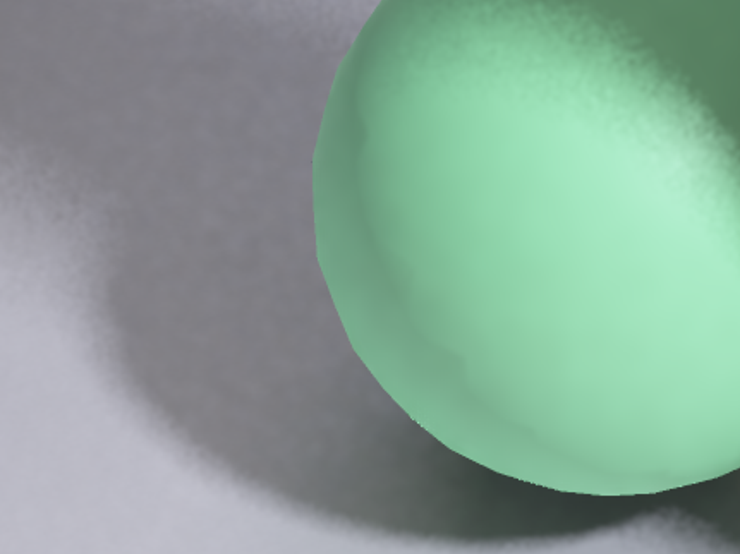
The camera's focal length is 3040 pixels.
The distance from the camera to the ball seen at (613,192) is 257 millimetres.
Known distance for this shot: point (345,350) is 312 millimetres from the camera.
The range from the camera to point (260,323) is 316 millimetres.
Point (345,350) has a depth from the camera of 312 millimetres.
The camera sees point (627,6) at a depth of 261 millimetres.
